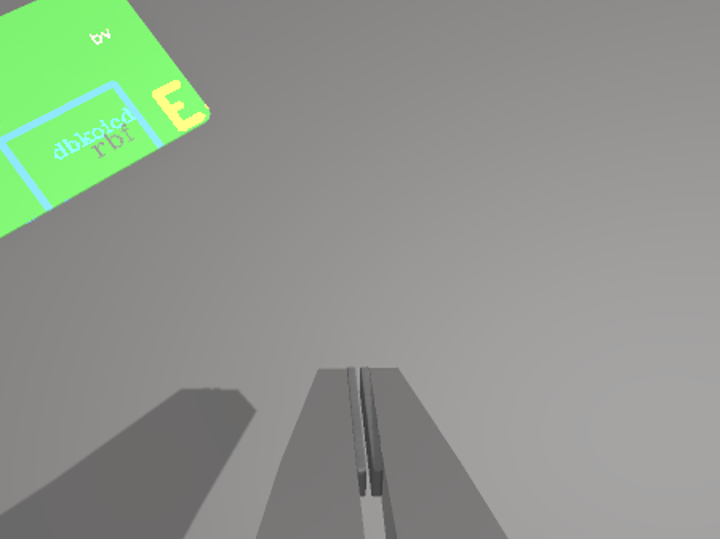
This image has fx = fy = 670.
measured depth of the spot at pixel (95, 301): 16.6 centimeters.
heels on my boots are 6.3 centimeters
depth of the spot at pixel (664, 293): 22.2 centimeters.
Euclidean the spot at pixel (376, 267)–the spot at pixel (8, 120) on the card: 10.7 centimeters.
